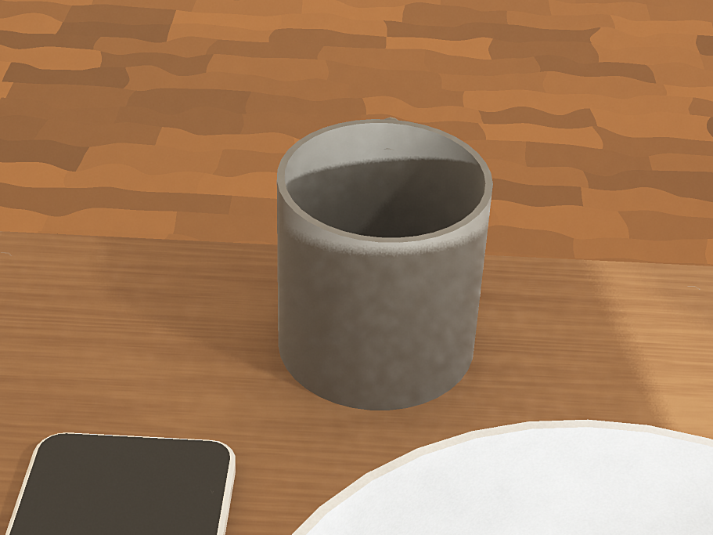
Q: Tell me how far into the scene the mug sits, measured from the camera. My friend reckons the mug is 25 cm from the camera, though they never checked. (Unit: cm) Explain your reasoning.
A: True size ~ 8.3 cm
Edges: (278, 263), (483, 263)
Apparent size = 483 - 278 = 205 px
Focal length ~ 1290 px
Distance from the camera = focal length * true size / apparent size = 1290 * 8.3 / 205 = 52.2 cm
